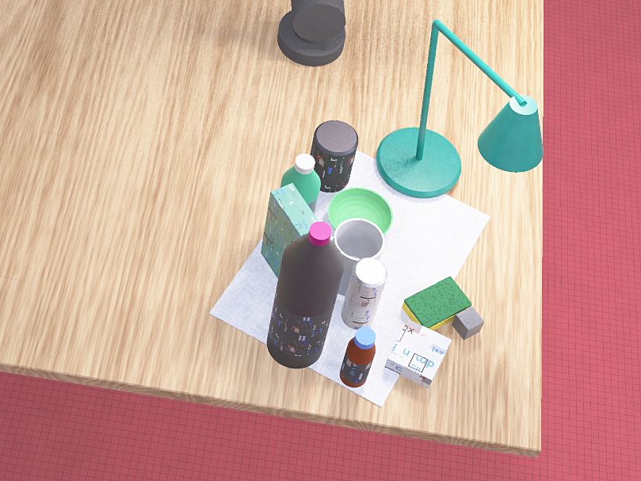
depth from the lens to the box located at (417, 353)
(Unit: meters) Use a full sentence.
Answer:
The distance from the camera to the box located at (417, 353) is 1.92 m.
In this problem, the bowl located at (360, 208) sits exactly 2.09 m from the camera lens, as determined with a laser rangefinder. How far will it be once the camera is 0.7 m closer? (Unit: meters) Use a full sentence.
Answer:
That would be 1.39 m.
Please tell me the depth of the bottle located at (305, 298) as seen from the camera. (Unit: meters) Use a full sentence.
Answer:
The distance between the lens and the bottle located at (305, 298) is 1.74 m.
